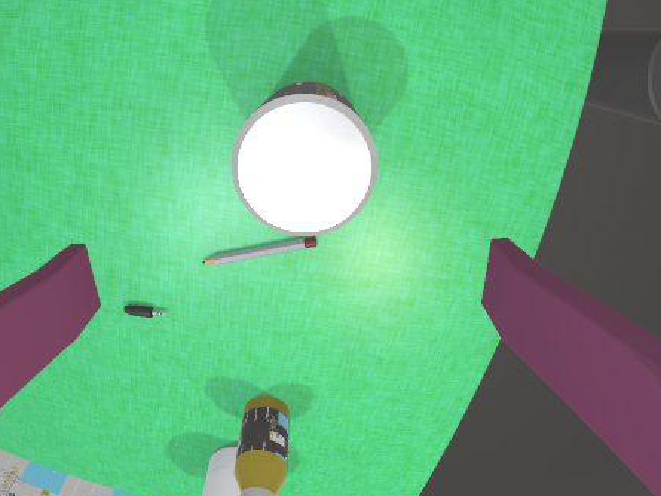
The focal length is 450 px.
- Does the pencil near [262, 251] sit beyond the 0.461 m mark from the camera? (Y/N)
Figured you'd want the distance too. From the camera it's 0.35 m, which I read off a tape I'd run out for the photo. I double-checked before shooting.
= N
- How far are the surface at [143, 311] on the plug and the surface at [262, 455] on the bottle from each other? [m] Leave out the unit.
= 0.161
